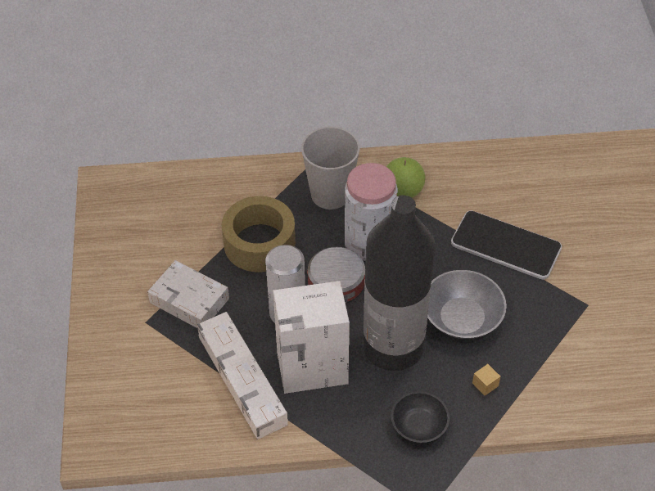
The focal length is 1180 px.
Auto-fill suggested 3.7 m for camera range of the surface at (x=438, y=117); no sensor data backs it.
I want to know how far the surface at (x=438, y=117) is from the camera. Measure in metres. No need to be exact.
approx. 2.9 m
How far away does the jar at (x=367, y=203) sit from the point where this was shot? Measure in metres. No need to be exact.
approx. 1.7 m
